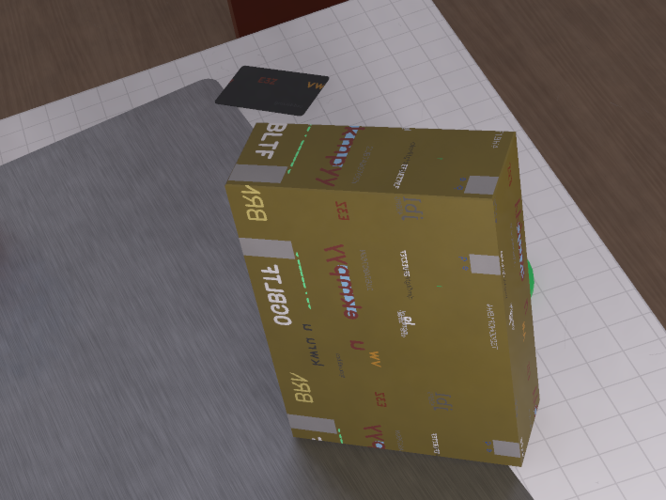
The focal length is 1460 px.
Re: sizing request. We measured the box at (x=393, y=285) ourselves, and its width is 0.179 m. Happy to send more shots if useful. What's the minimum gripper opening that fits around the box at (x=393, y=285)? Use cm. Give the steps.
Real size ≈ 17.9 cm, as given
No estimate is needed, so the answer is 17.9 cm.
